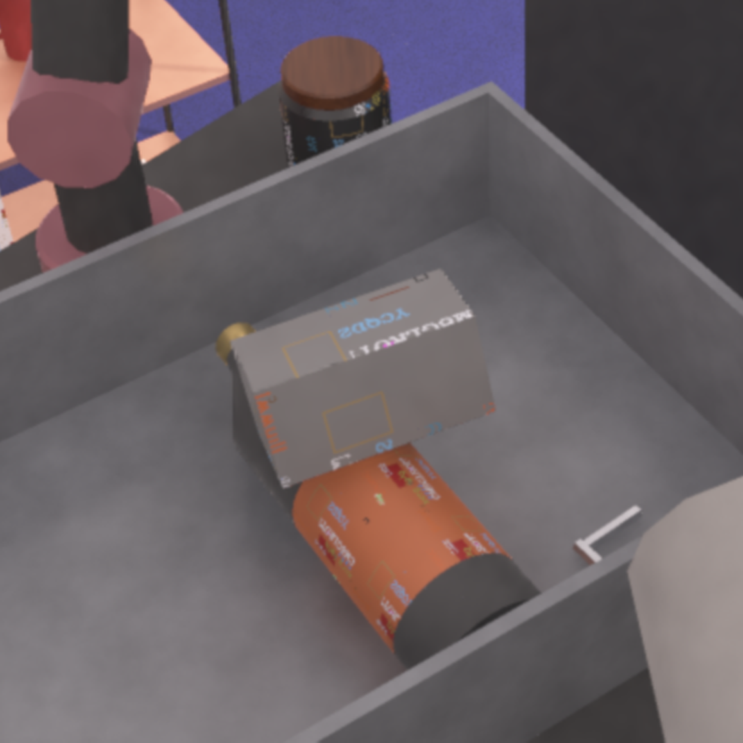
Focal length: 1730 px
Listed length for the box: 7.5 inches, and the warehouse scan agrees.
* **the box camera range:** 54.3 inches.
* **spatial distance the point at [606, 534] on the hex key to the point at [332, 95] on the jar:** 21.2 inches.
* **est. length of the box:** 7.5 inches.
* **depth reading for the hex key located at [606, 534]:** 59.4 inches.
